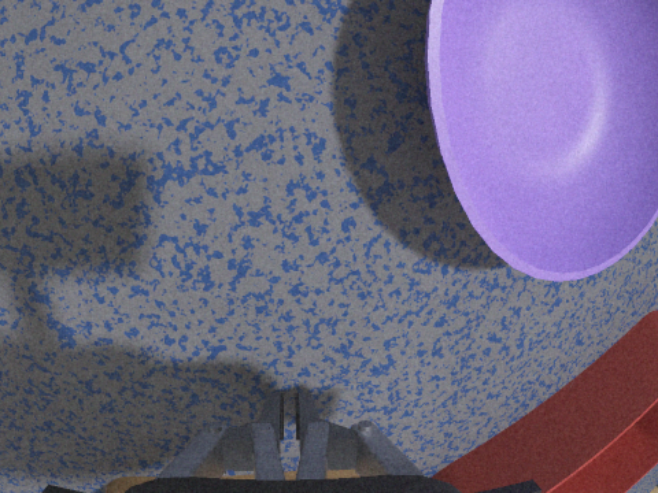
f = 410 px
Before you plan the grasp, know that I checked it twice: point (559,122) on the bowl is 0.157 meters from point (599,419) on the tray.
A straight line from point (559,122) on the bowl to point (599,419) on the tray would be 0.157 meters long.
